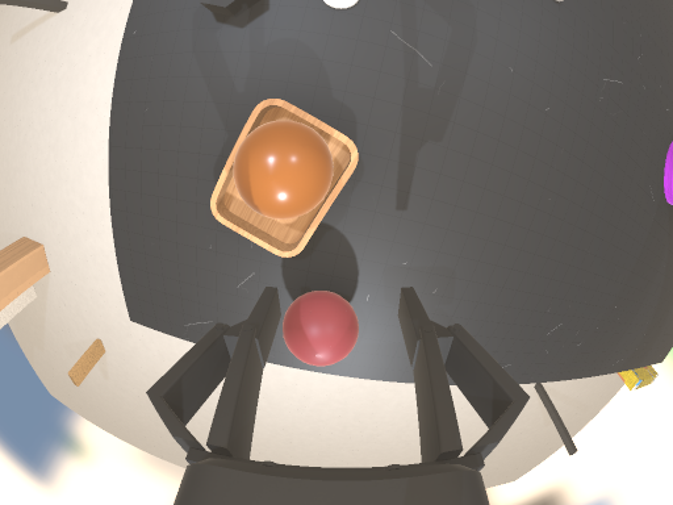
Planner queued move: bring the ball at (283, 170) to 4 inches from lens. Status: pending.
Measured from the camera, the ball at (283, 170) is 5 inches away.
